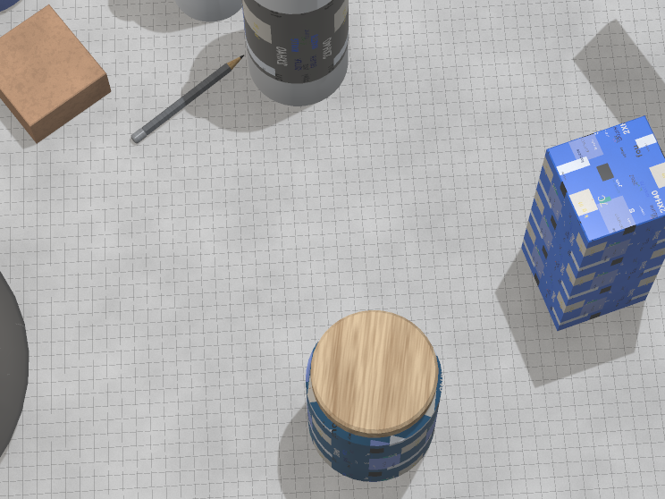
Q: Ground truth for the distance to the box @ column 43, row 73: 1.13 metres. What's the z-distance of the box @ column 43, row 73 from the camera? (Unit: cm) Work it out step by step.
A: Depth ≈ 113.0 cm (your figure)
So the depth is 113.0 cm.
